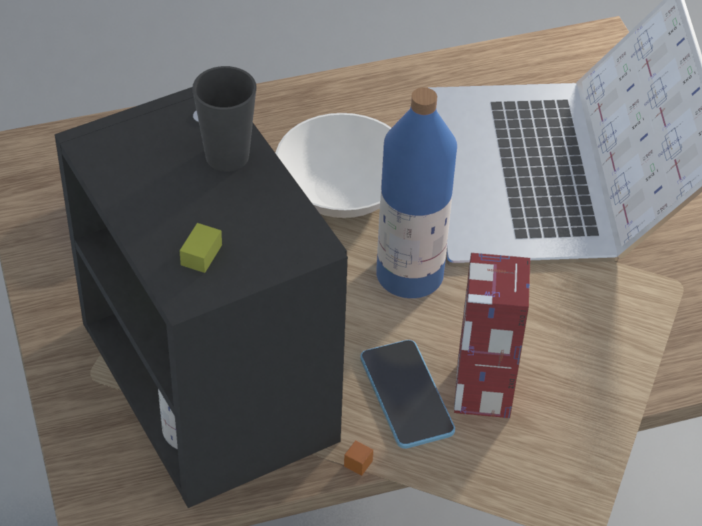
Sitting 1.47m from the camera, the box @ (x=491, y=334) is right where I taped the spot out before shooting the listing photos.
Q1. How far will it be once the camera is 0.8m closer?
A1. It works out to 0.67m.

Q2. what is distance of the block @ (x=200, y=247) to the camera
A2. The depth is 1.32m.

